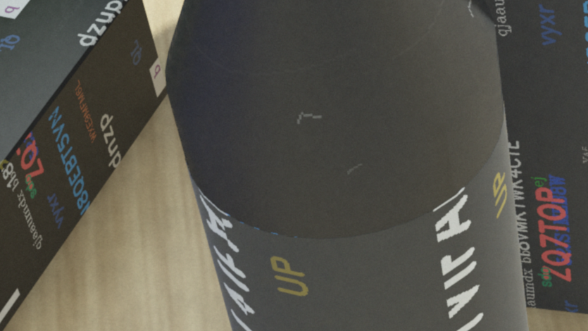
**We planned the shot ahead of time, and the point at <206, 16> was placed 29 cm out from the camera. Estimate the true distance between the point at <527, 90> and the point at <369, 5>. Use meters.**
I get 0.09 m.

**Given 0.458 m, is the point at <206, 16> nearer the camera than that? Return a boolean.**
True

